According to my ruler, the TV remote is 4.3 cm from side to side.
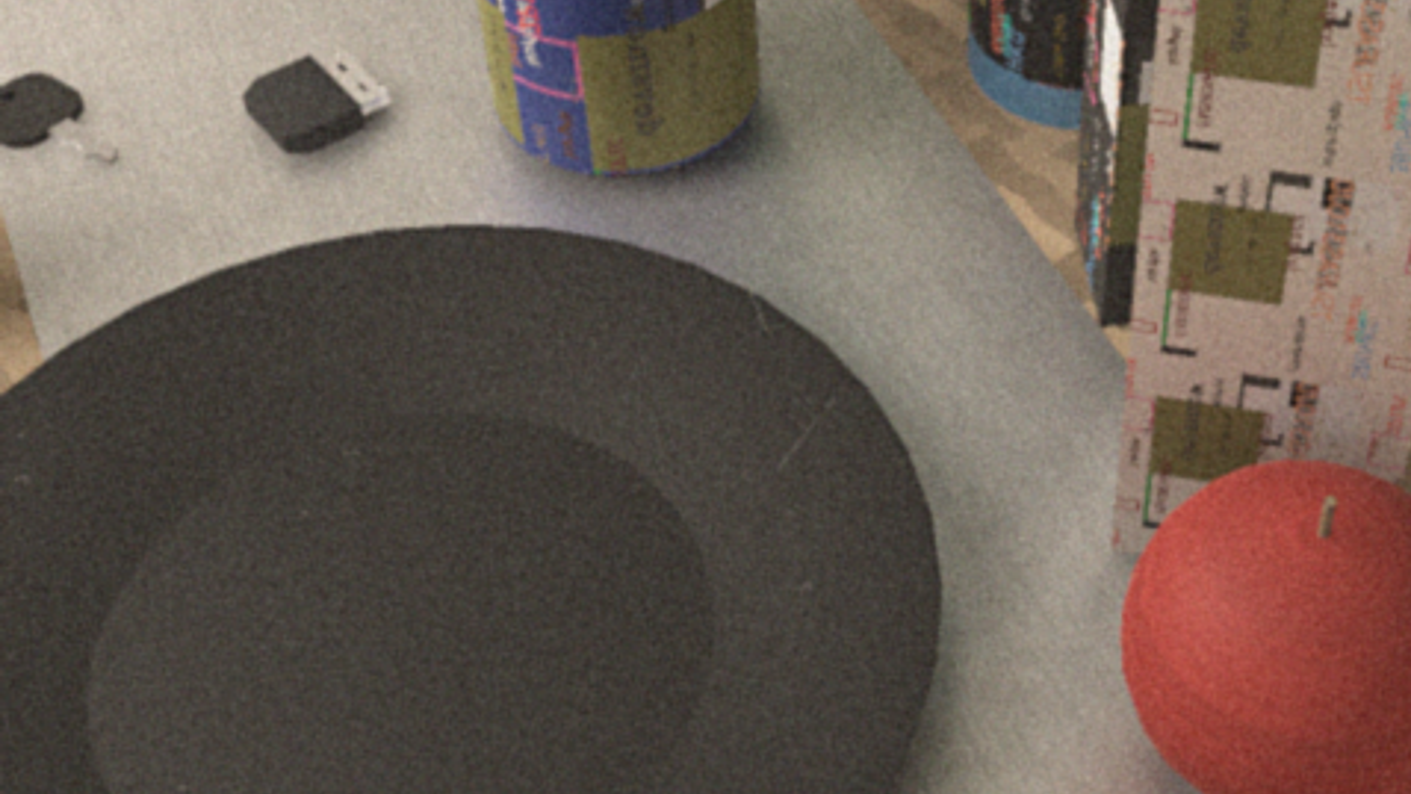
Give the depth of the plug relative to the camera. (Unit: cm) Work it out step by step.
Real size ≈ 3.4 cm
Edges: (260, 126), (367, 76)
Size in the image = √((367 − 260)² + (126 − 76)²) = 118 px
Focal length ≈ 2300 px
Distance from the camera = focal length × real size / size in the image = 2300 × 3.4 / 118 = 66.3 cm
